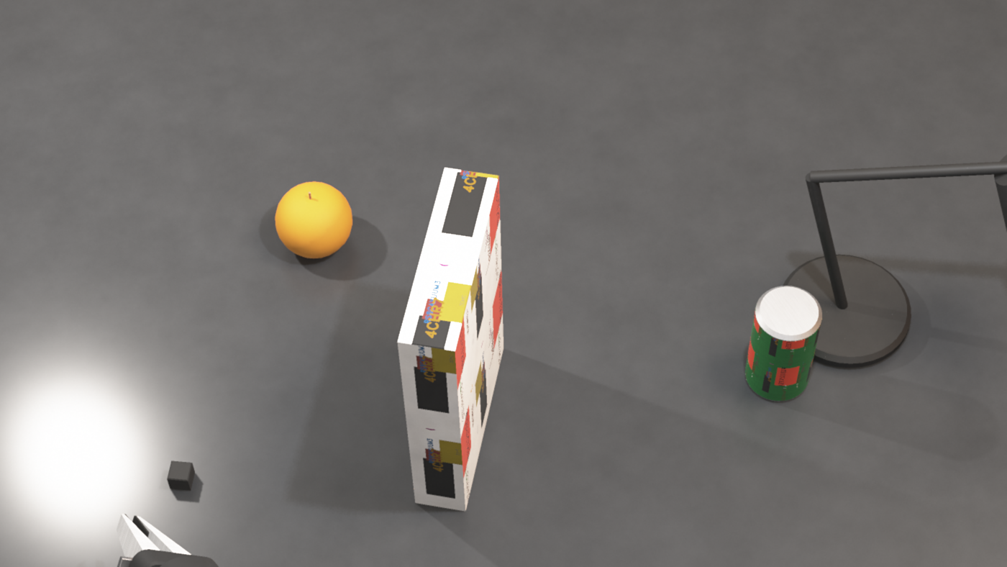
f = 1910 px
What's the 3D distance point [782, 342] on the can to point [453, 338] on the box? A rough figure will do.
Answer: 38 cm.
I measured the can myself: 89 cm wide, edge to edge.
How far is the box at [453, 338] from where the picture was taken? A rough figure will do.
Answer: 167 cm.
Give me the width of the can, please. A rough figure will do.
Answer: I think there's been a mix-up: it looks like 6 cm, not 89 cm.
